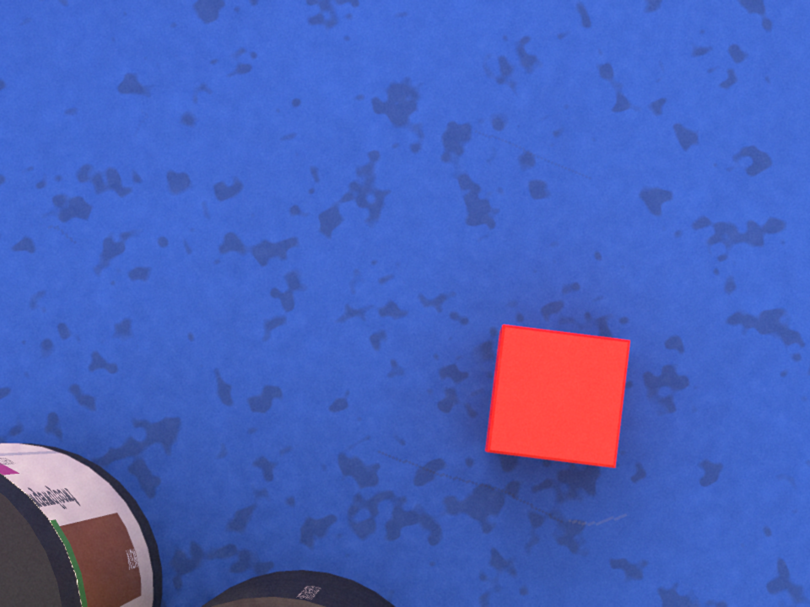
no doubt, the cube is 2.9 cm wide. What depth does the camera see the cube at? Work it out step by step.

Actual size ≈ 2.9 cm (your figure)
Endpoints: (492, 388), (622, 404)
Size in pixels = √((622 − 492)² + (404 − 388)²) = 131 px
Focal length ≈ 1910 px
Depth = focal length × actual size ÷ size in pixels = 1910 × 2.9 ÷ 131 = 42.3 cm
